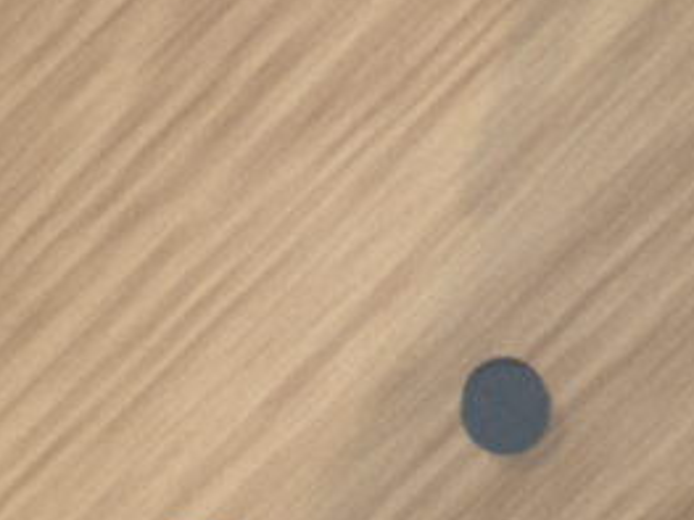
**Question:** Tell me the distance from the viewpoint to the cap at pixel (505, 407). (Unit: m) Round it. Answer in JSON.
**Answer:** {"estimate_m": 0.26}

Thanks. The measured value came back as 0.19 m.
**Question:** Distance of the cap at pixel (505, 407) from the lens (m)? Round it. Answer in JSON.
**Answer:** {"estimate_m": 0.19}

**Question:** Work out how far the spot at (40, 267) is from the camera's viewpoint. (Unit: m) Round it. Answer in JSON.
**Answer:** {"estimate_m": 0.22}

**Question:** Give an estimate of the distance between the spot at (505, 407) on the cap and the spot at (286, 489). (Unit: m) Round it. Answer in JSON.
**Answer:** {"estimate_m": 0.06}

